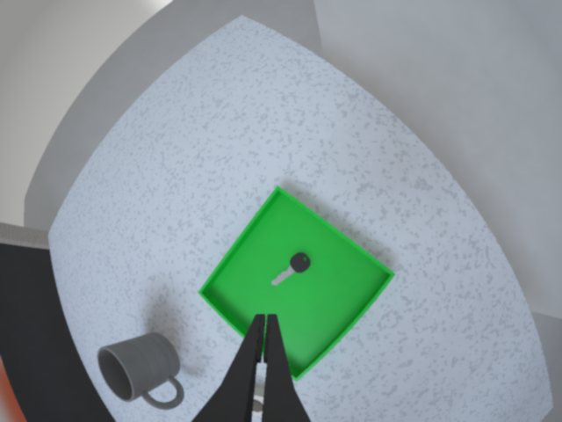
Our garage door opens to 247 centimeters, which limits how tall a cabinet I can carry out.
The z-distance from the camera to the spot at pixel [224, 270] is 24 centimeters.
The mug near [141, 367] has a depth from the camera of 18 centimeters.
